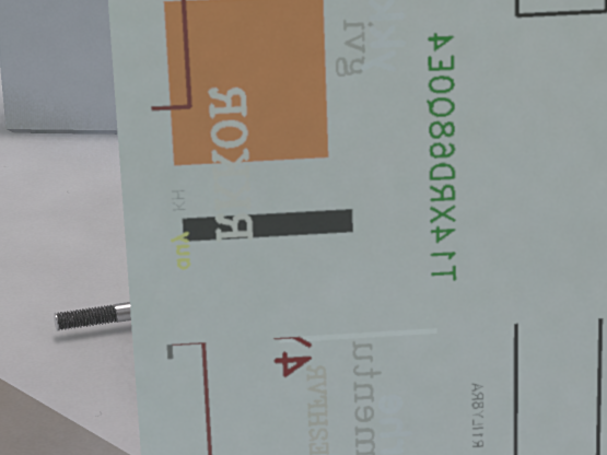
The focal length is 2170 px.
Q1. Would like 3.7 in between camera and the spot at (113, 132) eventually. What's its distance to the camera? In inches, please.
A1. 27.8 in

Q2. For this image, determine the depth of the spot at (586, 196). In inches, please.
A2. 11.7 in

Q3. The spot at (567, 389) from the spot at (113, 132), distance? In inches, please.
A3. 16.3 in

